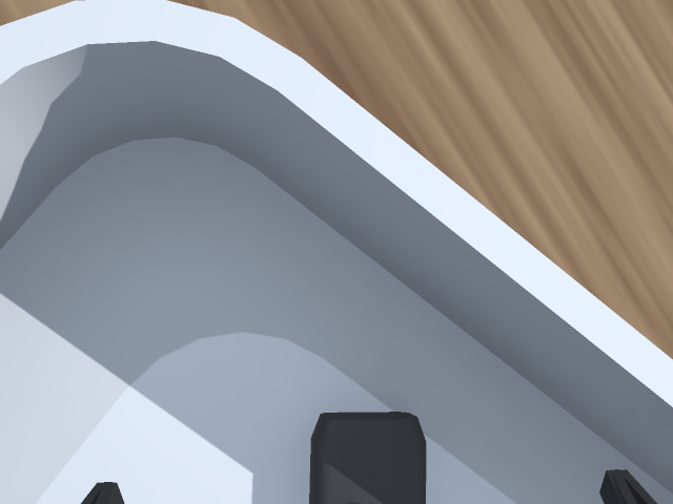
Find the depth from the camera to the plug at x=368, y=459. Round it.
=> 14 centimeters or so.
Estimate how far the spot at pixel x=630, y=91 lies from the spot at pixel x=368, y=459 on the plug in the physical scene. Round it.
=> Approximately 14 centimeters.
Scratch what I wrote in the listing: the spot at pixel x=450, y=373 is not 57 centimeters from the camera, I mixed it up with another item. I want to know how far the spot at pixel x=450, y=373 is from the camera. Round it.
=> 16 centimeters, roughly.
